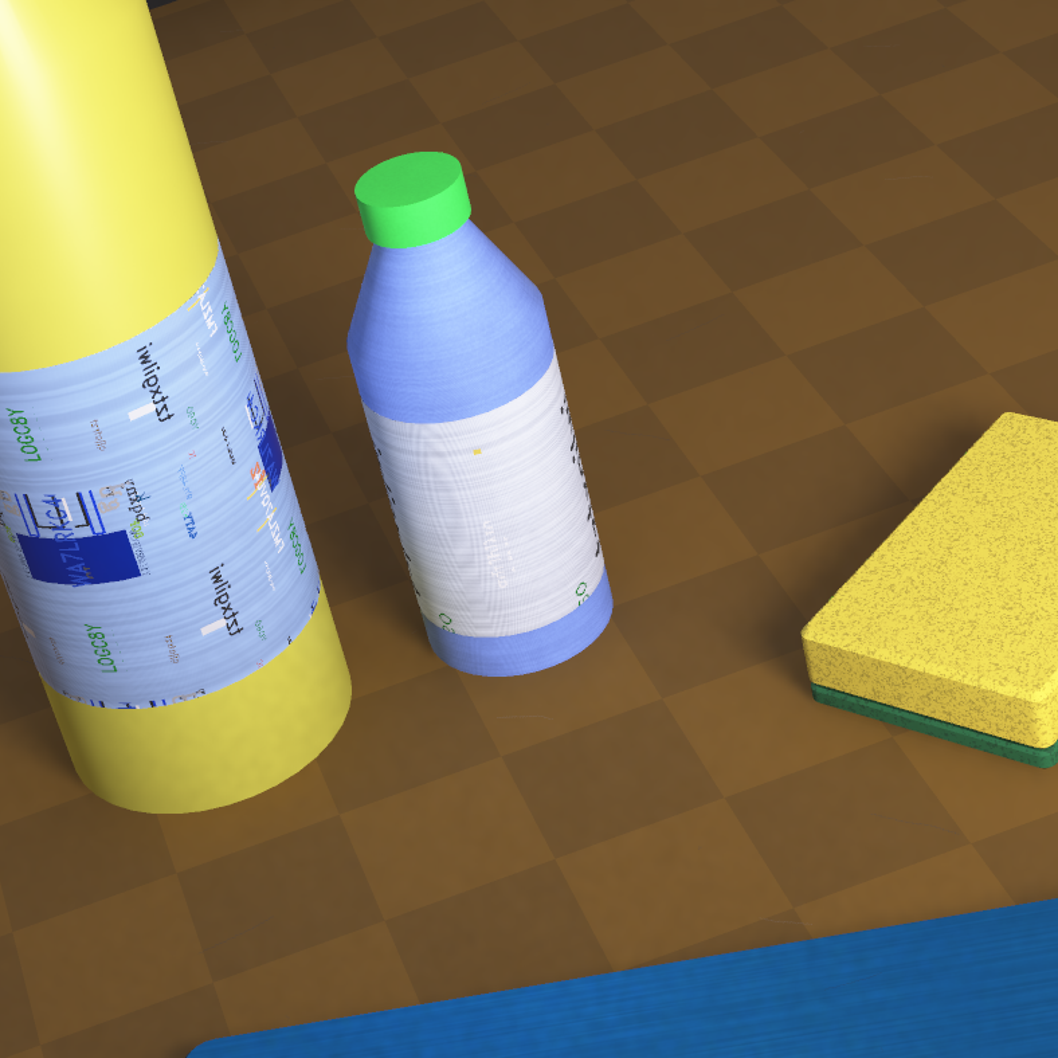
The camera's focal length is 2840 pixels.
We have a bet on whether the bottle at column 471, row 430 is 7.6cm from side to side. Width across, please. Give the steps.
Distance from the camera ≈ 80.4 cm
Endpoints: (372, 436), (563, 390)
Apparent size = √((563 - 372)² + (436 - 390)²) = 196 px
Actual size = distance from the camera × apparent size / focal length = 80.4 × 196 / 2840 = 5.5 cm
